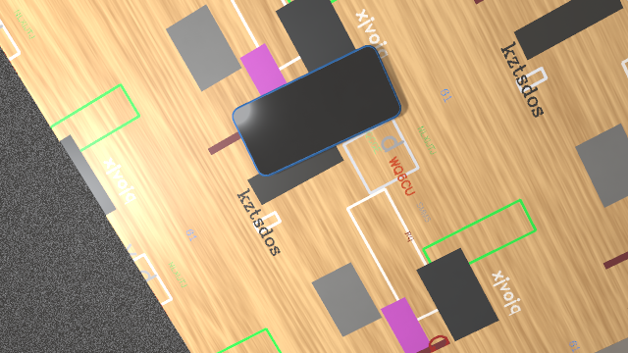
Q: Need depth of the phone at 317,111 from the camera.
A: approx. 0.345 meters
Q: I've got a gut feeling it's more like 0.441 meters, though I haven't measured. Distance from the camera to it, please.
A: approx. 0.345 meters
